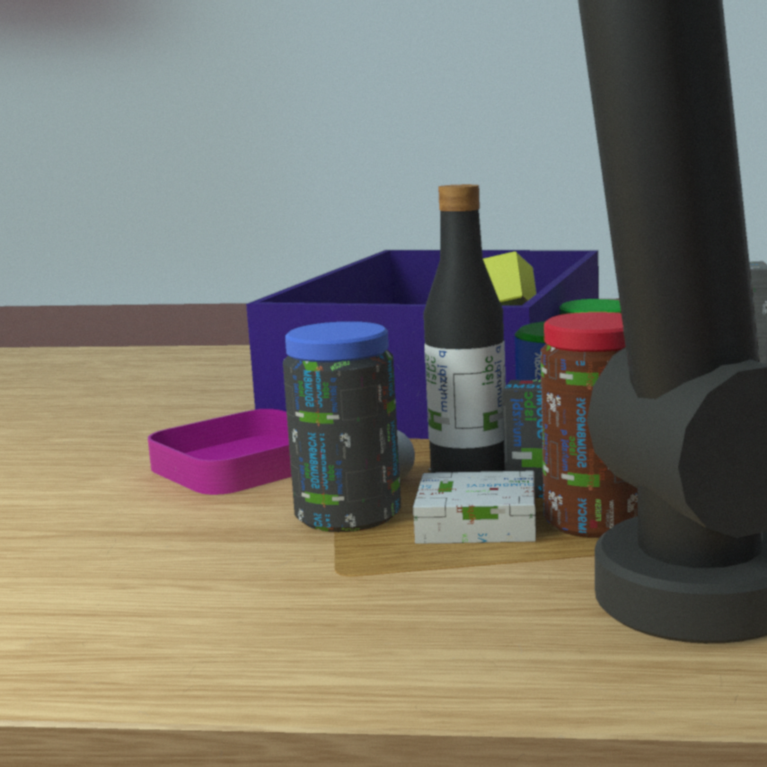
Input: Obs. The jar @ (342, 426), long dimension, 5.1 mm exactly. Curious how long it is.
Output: About 145 mm, going by the photo. Is 5.1 mm a typo?
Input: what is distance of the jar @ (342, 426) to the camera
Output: 780 mm.
